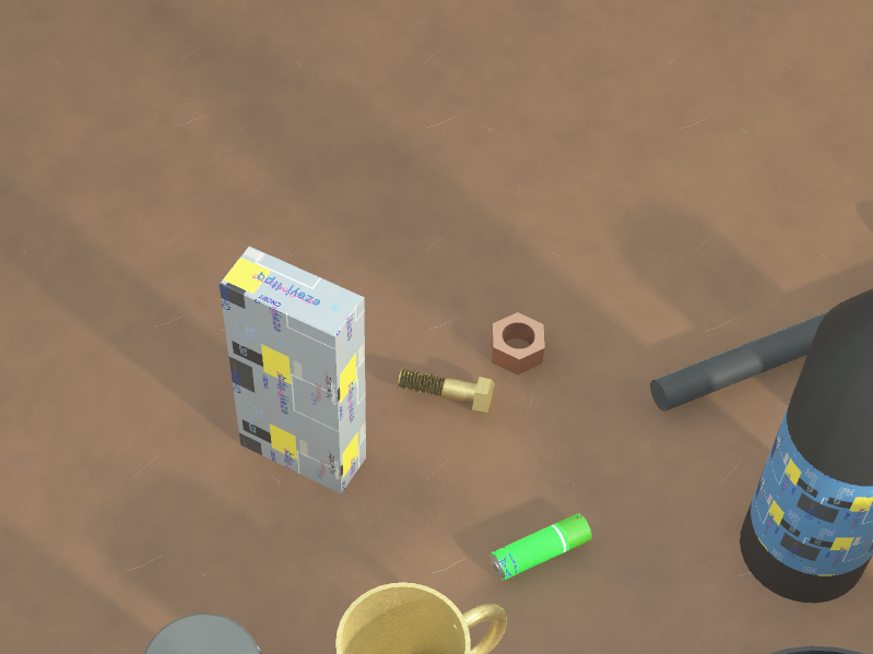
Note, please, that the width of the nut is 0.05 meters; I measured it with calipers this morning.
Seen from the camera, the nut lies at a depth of 1.574 meters.
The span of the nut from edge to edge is 0.05 meters.
